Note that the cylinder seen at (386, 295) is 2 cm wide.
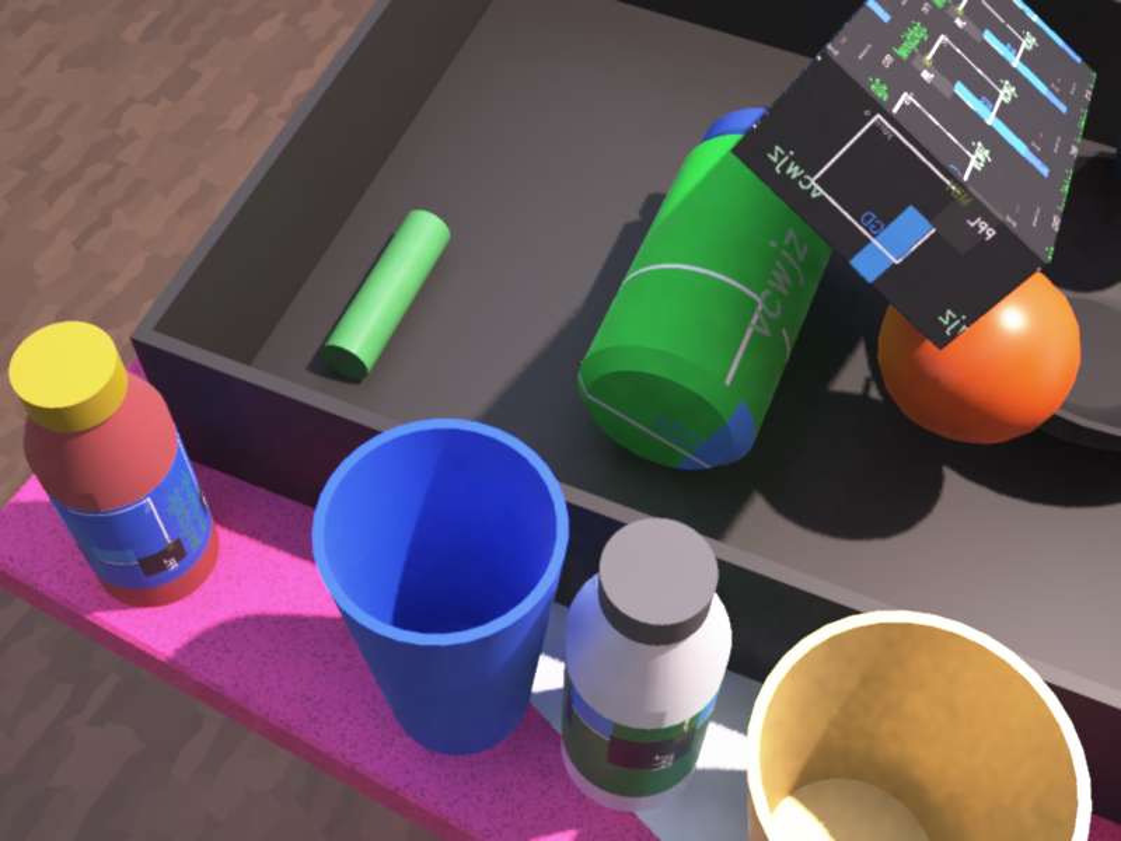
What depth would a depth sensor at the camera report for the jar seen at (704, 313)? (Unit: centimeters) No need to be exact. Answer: 52 cm
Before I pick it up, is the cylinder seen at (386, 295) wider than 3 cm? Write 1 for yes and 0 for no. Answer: 0
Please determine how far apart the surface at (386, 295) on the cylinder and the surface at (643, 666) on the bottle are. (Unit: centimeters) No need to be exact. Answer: 24 cm
